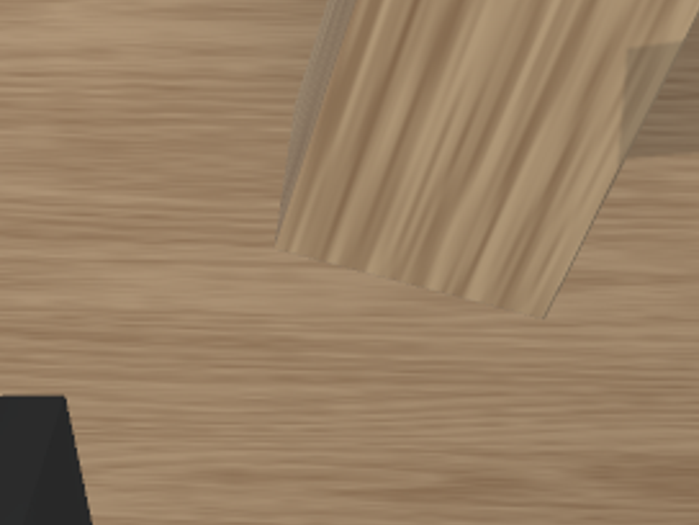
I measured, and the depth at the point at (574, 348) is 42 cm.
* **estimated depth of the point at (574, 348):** 42 cm.
